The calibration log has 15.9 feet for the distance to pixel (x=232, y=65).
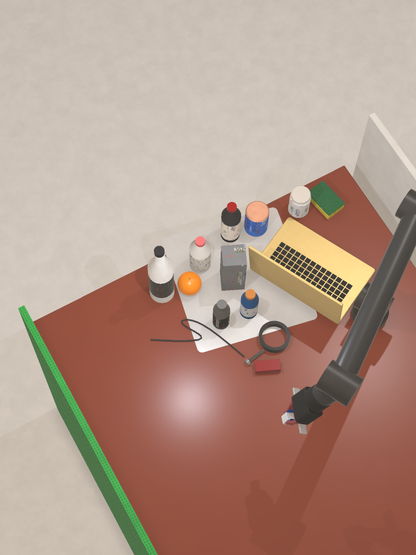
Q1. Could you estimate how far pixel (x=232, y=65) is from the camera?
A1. 15.9 feet.

